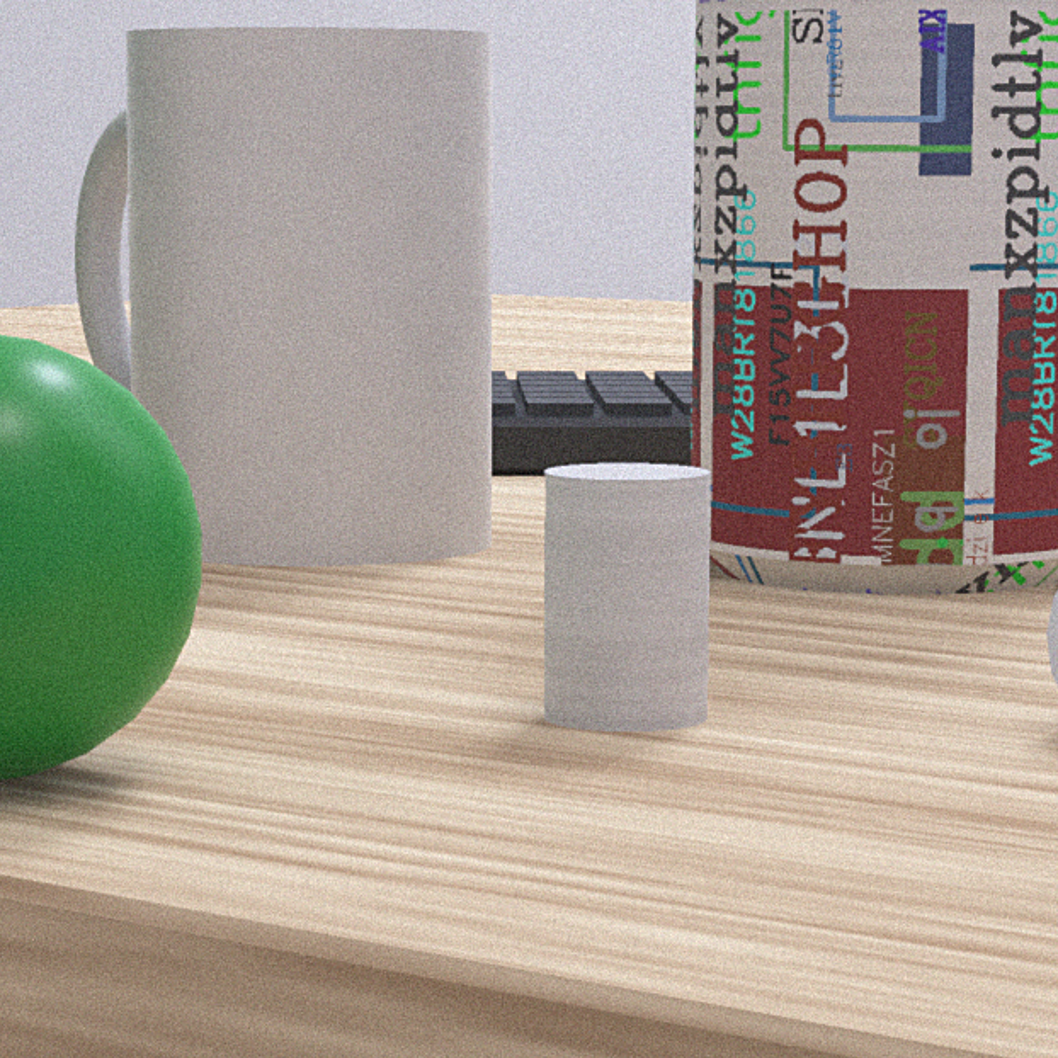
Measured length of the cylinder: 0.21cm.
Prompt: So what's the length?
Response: About 3.7cm, going by the photo. Is 0.21cm a typo?

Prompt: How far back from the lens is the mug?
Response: about 63.4cm

